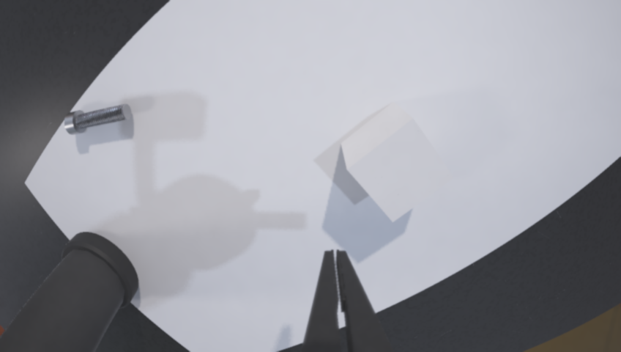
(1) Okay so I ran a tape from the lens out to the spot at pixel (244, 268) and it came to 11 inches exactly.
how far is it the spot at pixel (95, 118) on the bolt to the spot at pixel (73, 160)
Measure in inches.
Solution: roughly 2.7 inches
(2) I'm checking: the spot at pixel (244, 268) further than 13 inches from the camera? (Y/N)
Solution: N
